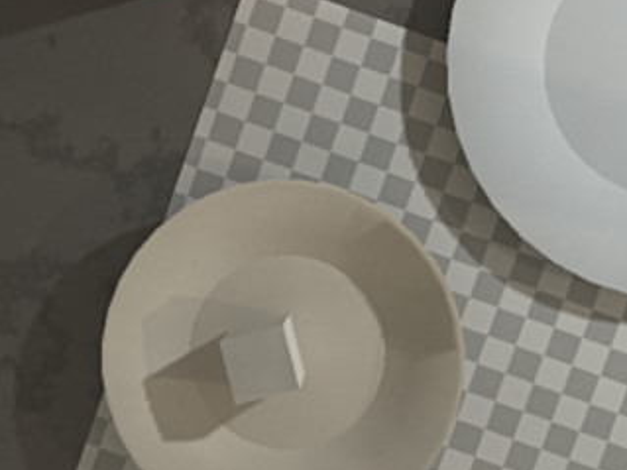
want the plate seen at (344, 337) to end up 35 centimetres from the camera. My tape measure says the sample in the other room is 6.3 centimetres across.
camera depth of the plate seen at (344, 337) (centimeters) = 41
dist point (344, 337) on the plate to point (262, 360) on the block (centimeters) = 5
